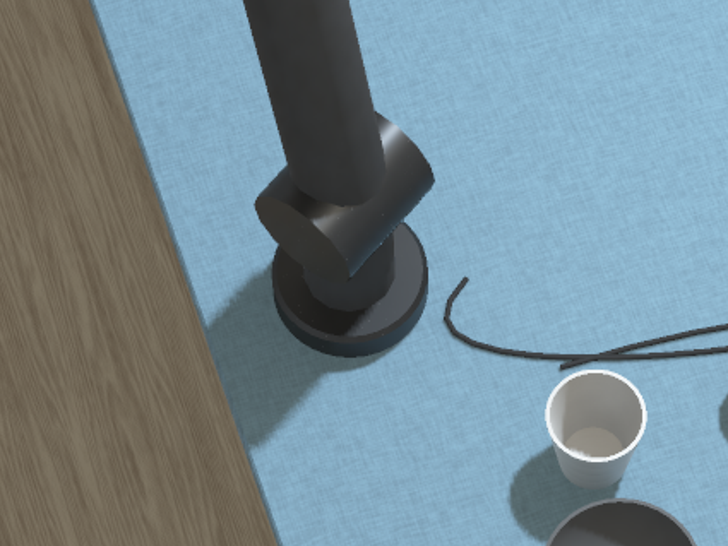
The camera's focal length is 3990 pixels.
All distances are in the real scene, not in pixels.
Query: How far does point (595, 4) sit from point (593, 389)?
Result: 0.38m
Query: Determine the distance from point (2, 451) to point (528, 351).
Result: 1.03m
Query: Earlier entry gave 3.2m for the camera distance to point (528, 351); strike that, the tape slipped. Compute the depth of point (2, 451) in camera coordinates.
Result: 4.04m
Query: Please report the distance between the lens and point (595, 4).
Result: 3.28m
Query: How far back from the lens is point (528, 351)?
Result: 3.14m
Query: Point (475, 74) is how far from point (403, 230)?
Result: 0.17m
